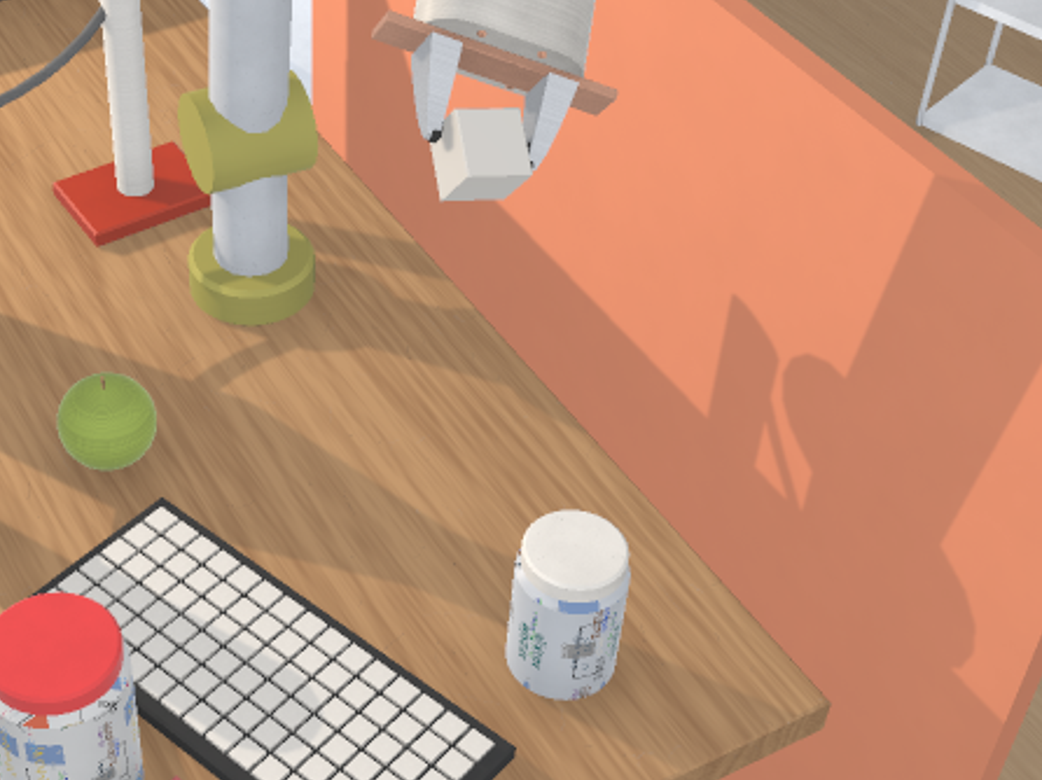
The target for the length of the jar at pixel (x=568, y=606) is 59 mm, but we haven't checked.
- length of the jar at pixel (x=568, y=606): 117 mm
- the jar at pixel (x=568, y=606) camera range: 1080 mm
